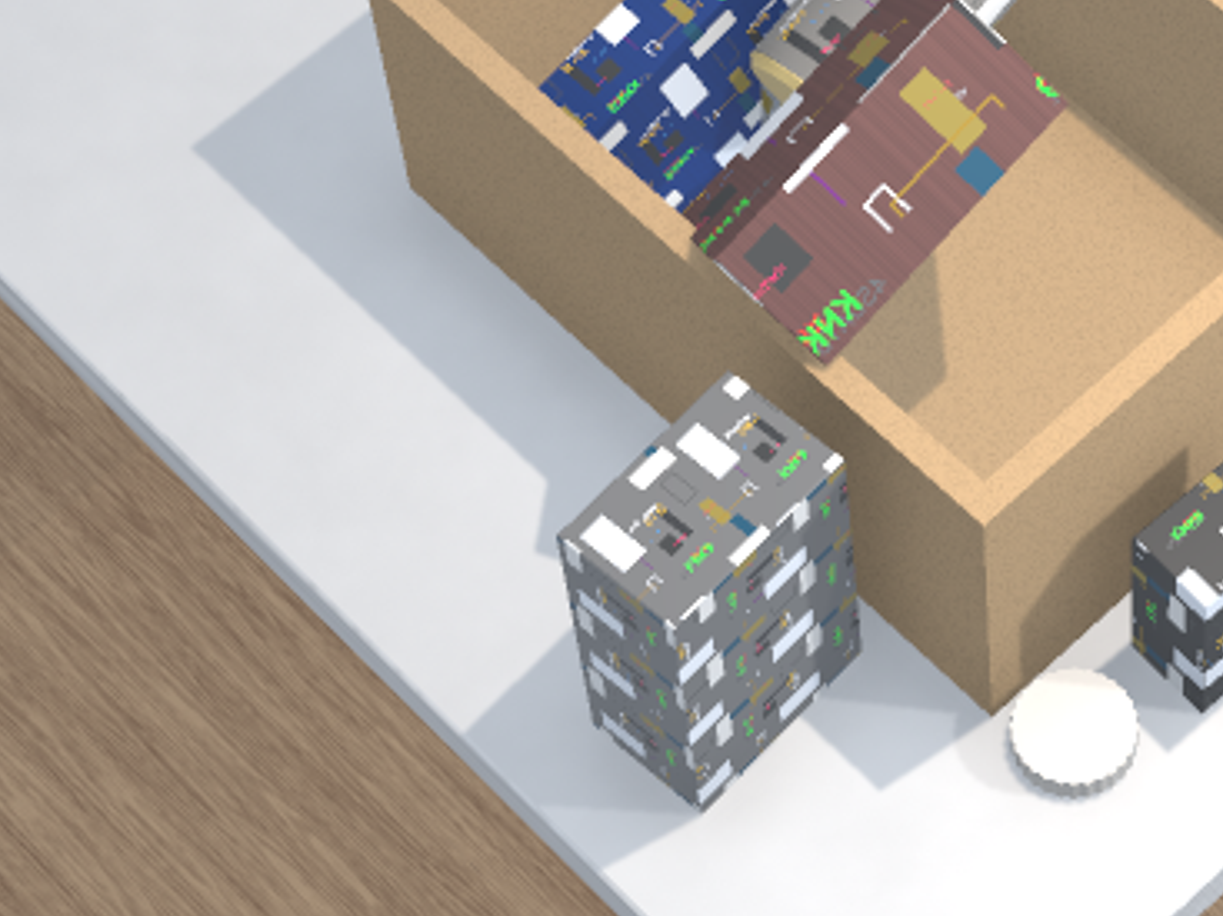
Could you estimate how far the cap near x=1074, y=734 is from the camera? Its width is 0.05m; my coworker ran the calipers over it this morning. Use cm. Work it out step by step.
Physical size = 5.0 cm (your figure)
Edges: (1011, 734), (1138, 734)
Apparent size = 1138 - 1011 = 127 px
Focal length: about 4810 px
Depth = focal length * physical size / apparent size = 4810 * 5.0 / 127 = 189.4 cm
